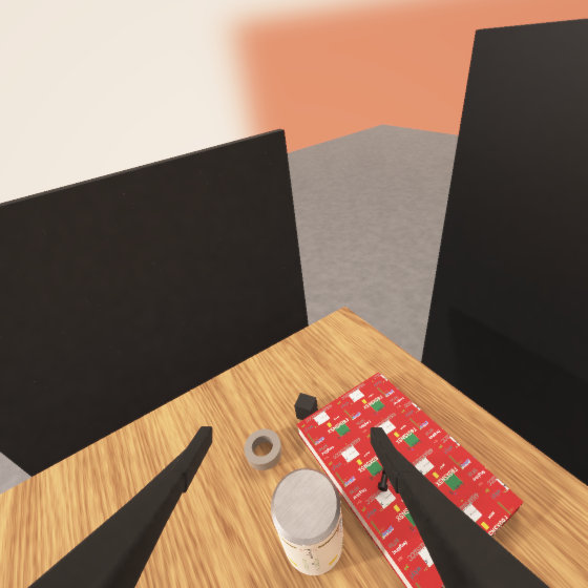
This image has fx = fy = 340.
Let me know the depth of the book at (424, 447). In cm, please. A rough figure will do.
Approximately 47 centimetres.

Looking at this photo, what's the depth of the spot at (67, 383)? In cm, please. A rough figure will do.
Approximately 69 centimetres.

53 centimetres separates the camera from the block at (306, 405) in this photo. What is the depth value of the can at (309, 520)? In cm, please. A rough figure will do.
Approximately 34 centimetres.

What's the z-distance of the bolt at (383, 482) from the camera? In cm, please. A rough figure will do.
Approximately 43 centimetres.

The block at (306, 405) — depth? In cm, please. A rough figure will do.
53 centimetres.

